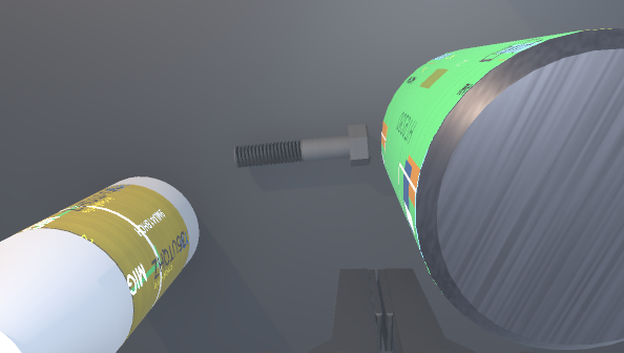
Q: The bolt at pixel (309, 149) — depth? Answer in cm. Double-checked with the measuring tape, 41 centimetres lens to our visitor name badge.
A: Looks like 19.9 cm.
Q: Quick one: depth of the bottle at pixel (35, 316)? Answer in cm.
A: Roughly 12.3 cm from the viewpoint.
